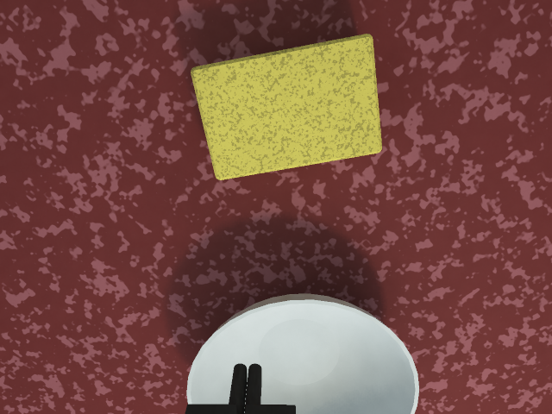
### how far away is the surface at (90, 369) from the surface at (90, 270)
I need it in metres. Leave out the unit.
0.104

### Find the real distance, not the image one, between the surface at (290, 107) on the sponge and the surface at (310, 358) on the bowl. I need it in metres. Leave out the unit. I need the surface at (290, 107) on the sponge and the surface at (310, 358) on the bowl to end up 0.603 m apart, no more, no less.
0.223

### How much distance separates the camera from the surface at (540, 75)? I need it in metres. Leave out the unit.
0.26

